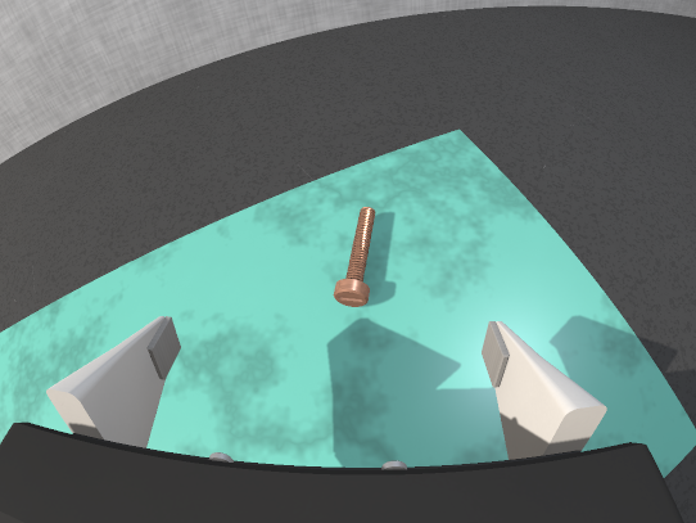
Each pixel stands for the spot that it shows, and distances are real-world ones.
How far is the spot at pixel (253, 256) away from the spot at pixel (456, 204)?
0.109 m
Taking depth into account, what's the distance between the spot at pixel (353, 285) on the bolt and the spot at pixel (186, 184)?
0.141 m
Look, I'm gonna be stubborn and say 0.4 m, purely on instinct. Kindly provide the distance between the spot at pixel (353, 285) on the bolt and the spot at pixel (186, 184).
0.141 m
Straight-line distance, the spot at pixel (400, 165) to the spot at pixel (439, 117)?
0.055 m
